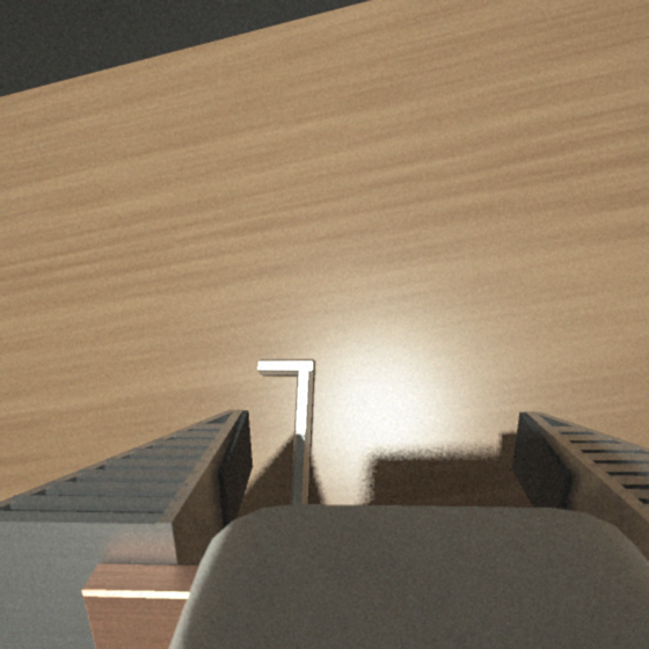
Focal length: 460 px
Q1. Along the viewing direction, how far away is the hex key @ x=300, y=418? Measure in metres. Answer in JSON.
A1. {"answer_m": 0.177}

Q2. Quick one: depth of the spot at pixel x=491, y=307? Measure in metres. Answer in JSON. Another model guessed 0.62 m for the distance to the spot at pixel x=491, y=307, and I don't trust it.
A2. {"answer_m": 0.18}

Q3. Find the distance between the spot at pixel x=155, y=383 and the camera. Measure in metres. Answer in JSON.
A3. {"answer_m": 0.198}

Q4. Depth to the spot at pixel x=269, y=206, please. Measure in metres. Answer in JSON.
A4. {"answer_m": 0.211}

